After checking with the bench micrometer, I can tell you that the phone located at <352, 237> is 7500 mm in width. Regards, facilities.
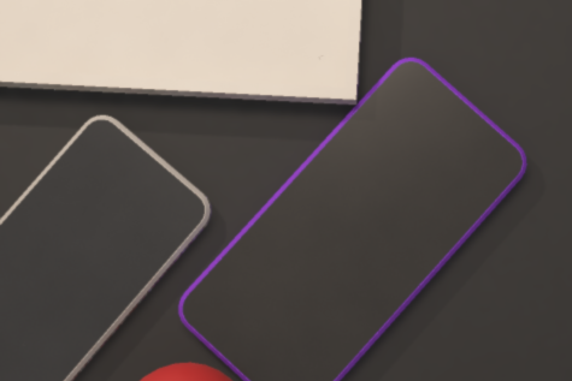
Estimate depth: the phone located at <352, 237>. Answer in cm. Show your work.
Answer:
7500 mm can't be right, so I'll go by the picture.
Physical size ≈ 7.6 cm
Endpoints: (289, 179), (415, 294)
Size in the image = √((415 - 289)² + (294 - 179)²) = 171 px
Focal length ≈ 1140 px
Depth = focal length · physical size / size in the image = 1140 · 7.6 / 171 = 50.7 cm
